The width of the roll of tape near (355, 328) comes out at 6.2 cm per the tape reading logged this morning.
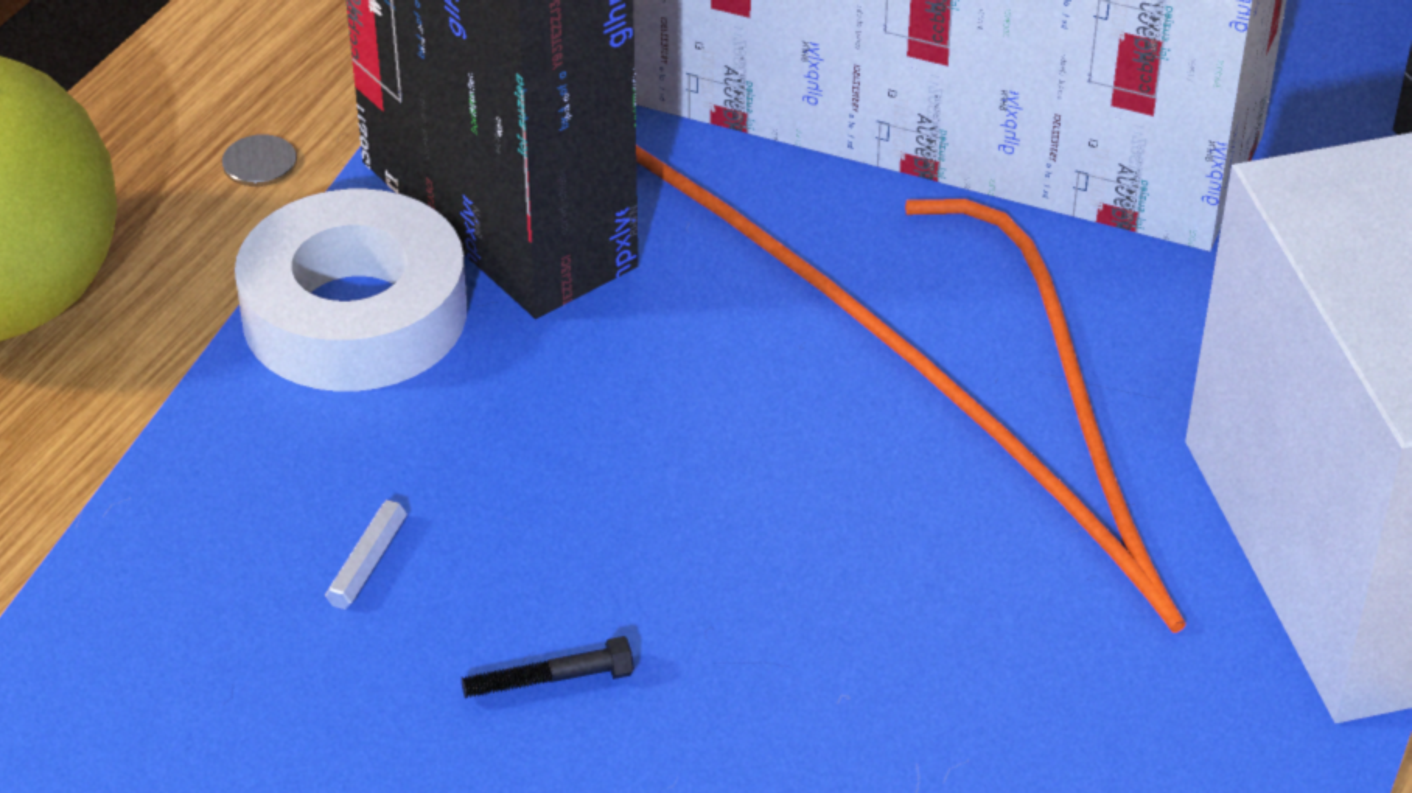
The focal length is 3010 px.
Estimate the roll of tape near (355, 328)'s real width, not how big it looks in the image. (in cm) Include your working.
Physical span ≈ 6.2 cm (from the question)
Answer: 6.2 cm
